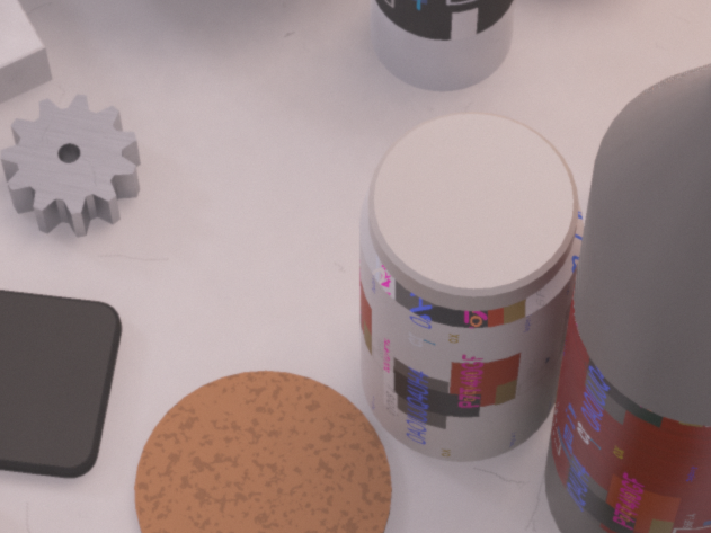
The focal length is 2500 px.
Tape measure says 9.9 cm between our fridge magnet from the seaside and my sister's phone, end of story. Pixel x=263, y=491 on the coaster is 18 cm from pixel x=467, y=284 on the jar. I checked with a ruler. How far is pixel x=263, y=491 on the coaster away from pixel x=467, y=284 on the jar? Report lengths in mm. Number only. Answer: 180
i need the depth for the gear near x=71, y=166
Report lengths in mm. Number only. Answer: 1132
